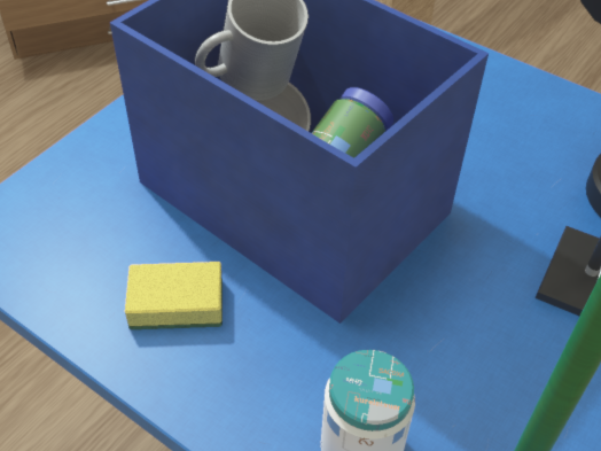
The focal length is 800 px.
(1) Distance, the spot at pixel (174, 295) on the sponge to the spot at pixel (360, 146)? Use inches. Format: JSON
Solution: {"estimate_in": 9.2}
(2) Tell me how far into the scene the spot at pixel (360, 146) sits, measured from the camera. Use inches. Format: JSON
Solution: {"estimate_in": 31}
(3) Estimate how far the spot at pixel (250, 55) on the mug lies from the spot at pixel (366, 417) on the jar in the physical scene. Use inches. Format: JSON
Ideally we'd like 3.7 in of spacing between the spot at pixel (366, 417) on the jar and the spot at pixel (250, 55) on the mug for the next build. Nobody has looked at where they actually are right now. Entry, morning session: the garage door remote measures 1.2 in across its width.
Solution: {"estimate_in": 14.8}
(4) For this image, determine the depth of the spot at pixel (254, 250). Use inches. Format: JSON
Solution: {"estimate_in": 33}
